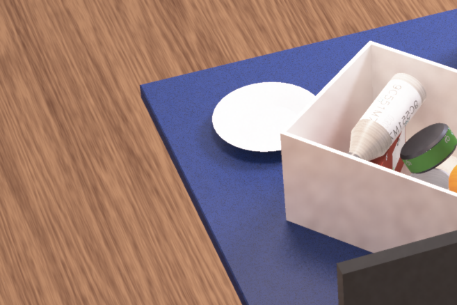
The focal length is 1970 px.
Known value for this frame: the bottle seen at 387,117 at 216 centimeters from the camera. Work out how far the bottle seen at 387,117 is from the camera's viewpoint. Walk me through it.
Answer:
Distance: about 216.0 cm (your figure)
There's nothing to calculate: the depth is 216.0 cm.
